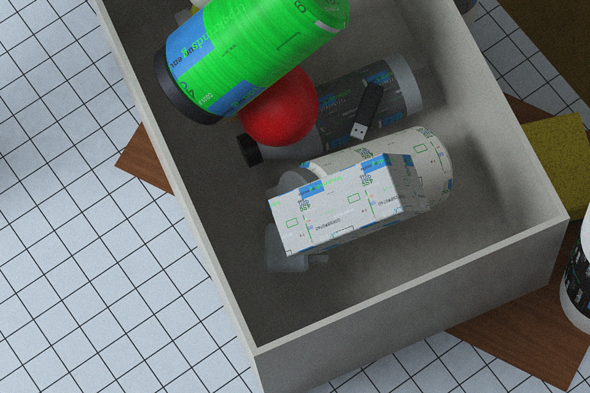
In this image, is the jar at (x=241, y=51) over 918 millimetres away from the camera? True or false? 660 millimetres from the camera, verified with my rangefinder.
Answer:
False.
